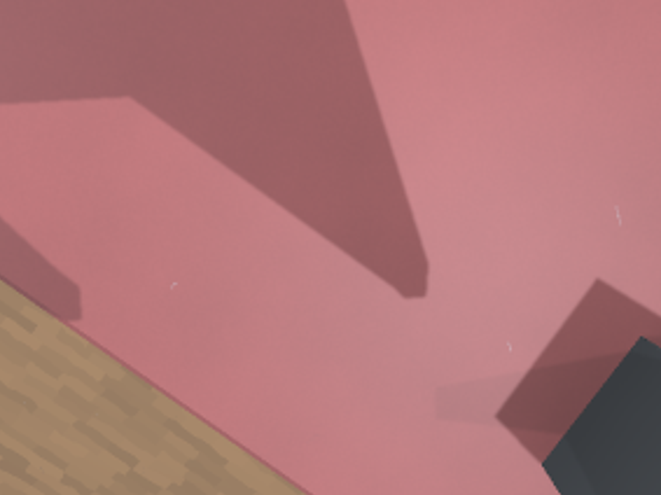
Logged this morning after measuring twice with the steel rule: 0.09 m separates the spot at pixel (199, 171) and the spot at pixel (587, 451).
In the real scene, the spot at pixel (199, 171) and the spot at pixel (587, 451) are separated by 0.09 m, point to point.
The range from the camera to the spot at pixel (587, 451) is 0.15 m.
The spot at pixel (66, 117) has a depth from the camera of 0.13 m.
